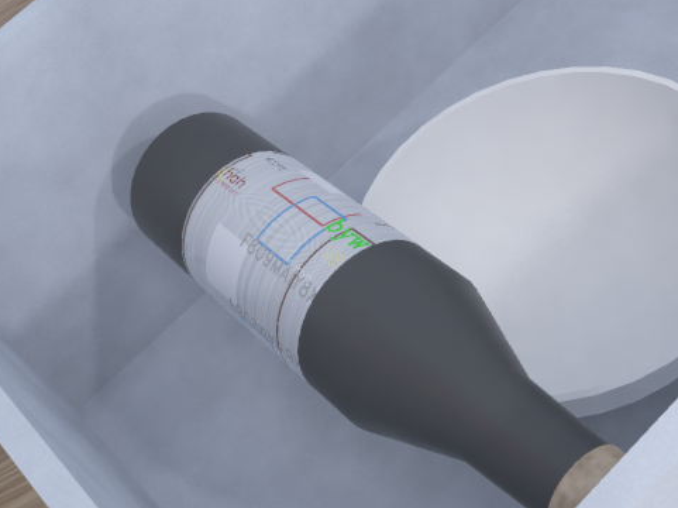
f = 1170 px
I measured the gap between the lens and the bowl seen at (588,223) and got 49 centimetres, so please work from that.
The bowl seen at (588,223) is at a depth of 49 centimetres.
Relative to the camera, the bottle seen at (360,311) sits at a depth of 36 centimetres.
